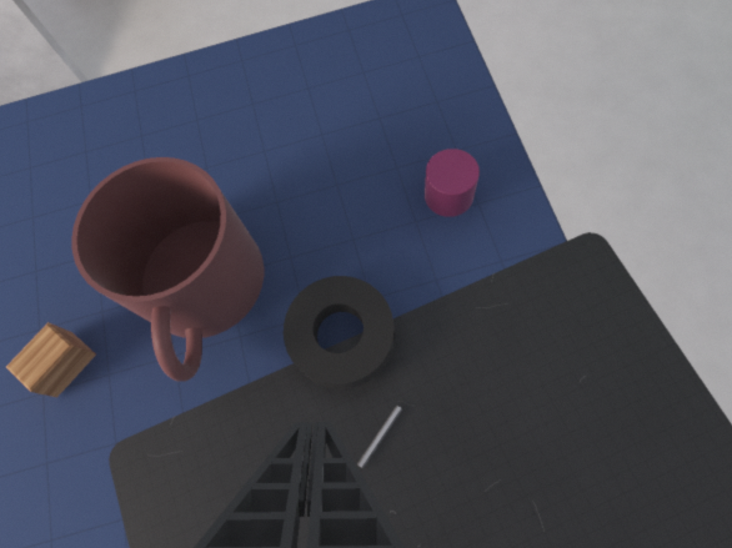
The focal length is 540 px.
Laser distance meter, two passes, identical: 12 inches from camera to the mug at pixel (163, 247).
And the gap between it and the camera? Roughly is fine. From what you told me, 12 inches.
